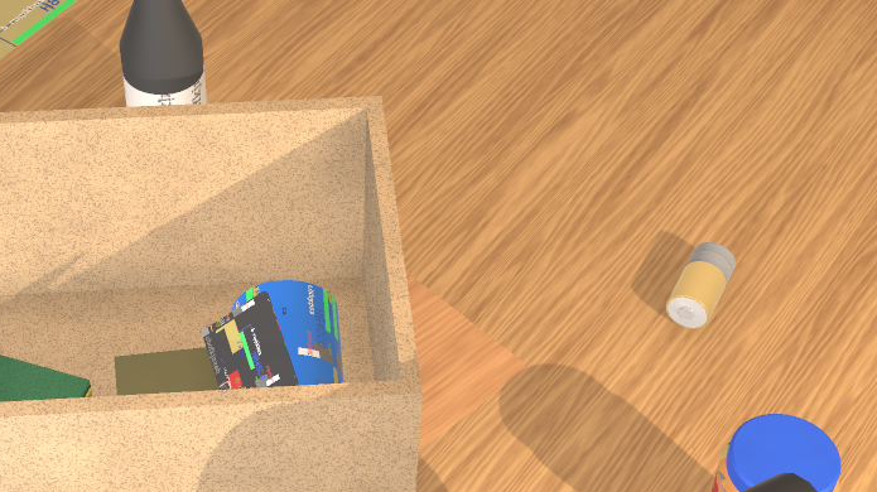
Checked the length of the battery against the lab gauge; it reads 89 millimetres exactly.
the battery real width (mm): 41
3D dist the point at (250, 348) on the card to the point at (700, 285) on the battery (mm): 466
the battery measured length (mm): 89
